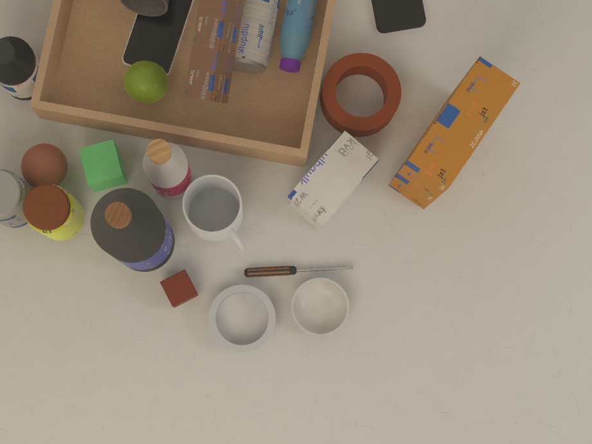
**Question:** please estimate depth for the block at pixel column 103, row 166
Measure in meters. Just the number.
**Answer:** 1.49

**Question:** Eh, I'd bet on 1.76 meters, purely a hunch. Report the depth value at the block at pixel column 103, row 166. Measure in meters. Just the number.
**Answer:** 1.49

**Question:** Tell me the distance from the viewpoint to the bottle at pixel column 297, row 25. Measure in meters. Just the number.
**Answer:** 1.54

